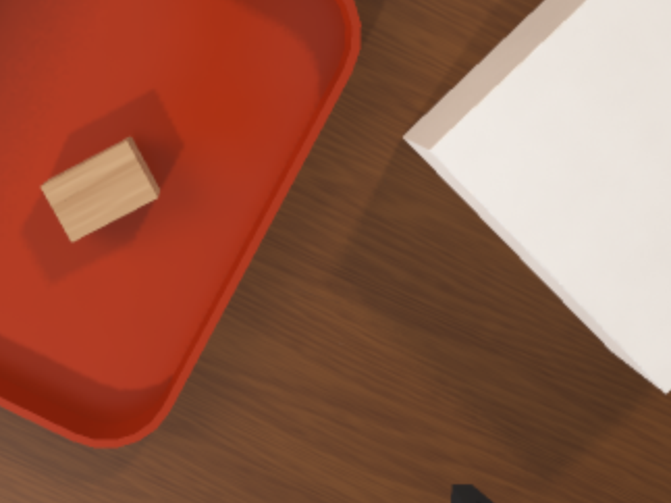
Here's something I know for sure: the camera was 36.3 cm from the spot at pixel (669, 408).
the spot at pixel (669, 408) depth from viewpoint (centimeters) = 36.3
